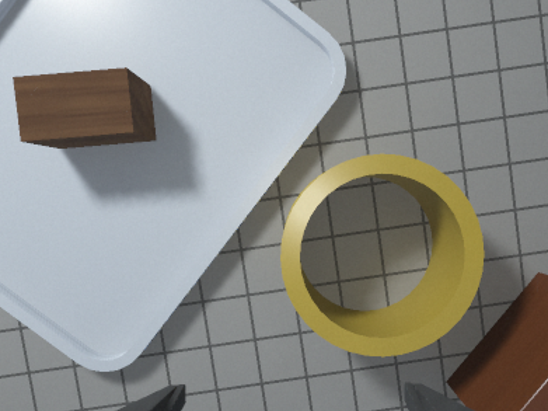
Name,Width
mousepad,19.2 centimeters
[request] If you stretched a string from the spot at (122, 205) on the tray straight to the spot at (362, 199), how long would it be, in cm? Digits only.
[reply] 13.3
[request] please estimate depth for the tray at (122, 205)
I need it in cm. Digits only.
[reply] 25.4
